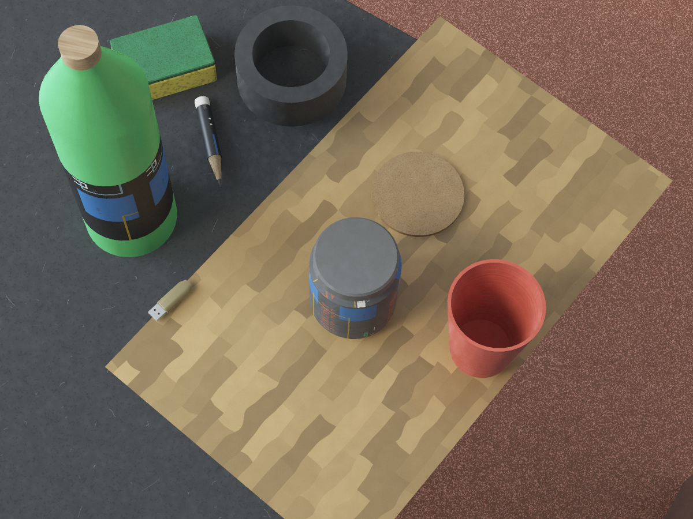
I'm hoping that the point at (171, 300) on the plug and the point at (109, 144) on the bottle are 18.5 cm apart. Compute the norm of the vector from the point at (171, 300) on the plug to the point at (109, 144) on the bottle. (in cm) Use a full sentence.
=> The Euclidean distance from the point at (171, 300) on the plug to the point at (109, 144) on the bottle measures 22.4 cm.
